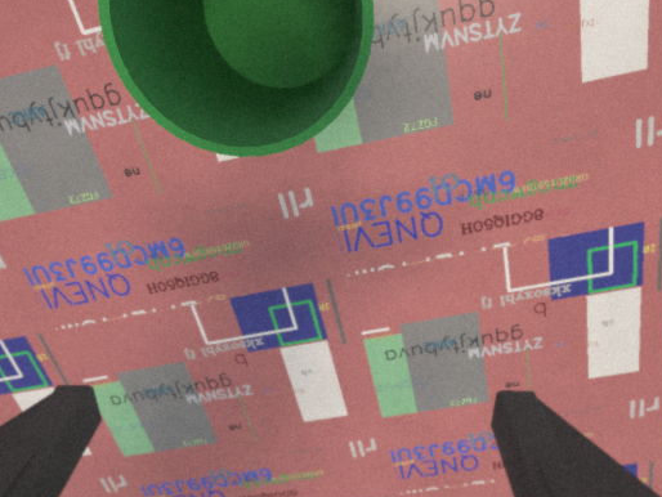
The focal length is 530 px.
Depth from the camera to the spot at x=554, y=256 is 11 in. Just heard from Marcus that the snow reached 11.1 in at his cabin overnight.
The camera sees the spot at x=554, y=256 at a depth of 11 in.
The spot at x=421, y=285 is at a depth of 11.4 in.
